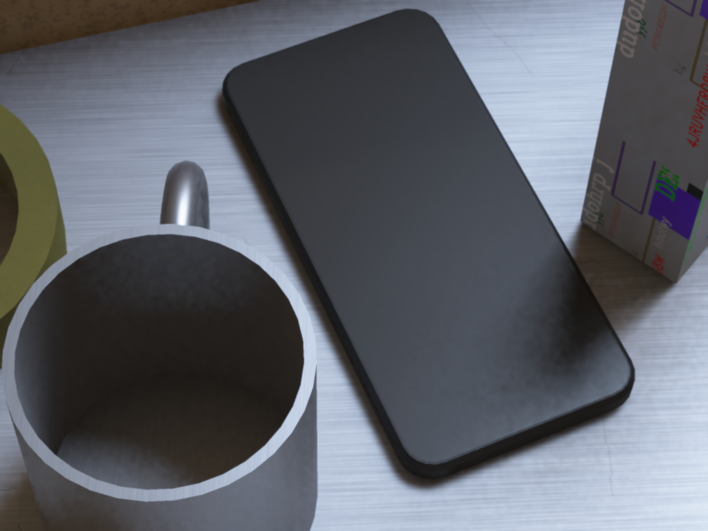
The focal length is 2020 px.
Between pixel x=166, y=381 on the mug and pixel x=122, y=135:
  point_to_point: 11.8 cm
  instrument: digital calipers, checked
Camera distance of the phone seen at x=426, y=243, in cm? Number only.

78.4

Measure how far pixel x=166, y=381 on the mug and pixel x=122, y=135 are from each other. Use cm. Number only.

11.8

